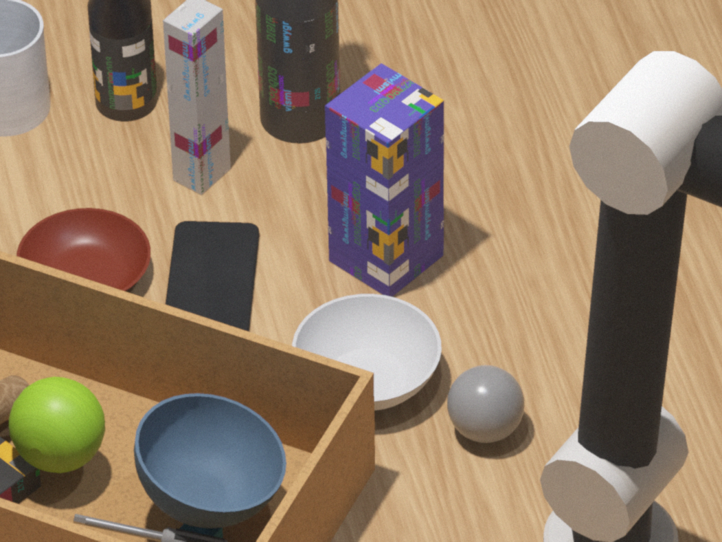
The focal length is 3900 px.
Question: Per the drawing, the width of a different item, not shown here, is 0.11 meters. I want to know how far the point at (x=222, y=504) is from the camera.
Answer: 3.27 meters

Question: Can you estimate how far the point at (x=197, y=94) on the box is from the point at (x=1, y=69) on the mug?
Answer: 0.21 meters

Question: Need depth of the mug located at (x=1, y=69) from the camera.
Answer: 3.59 meters

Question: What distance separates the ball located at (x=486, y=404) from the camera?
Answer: 3.32 meters

